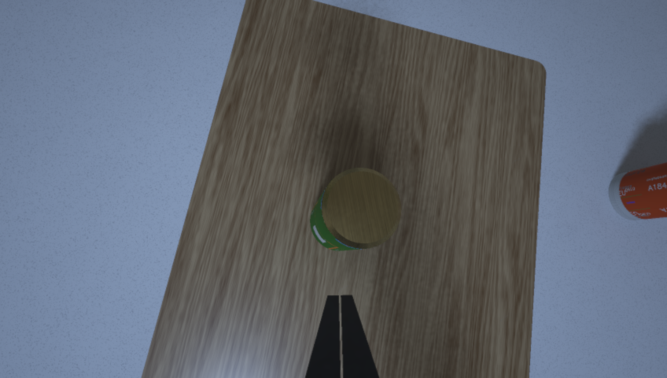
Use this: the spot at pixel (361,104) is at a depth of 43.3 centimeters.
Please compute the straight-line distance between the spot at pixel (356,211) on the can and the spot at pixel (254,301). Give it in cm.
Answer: 17.2
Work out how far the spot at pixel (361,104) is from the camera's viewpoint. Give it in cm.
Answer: 43.3
